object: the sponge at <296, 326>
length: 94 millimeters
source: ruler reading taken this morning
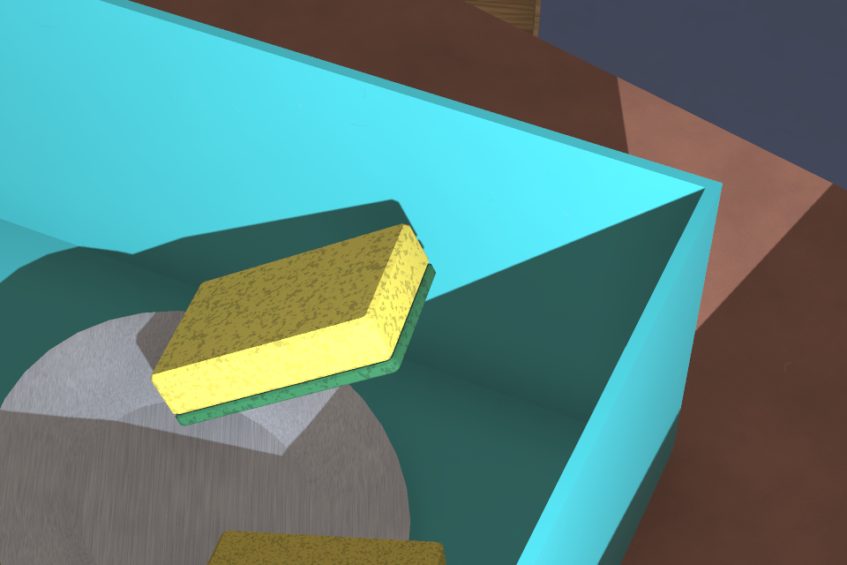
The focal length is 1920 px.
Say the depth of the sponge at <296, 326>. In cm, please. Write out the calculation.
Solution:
Physical size ≈ 9.4 cm (given)
Edges: (153, 370), (430, 288)
Size in pixels = √((430 − 153)² + (370 − 288)²) = 289 px
Distance from the camera = focal length × physical size ÷ size in pixels = 1920 × 9.4 ÷ 289 = 62.4 cm
